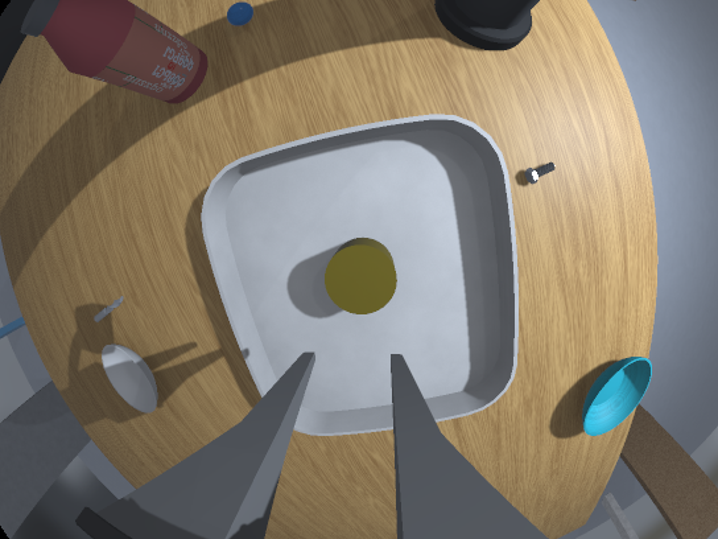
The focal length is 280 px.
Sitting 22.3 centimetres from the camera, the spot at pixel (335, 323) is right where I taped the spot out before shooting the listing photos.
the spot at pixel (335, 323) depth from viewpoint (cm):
22.3
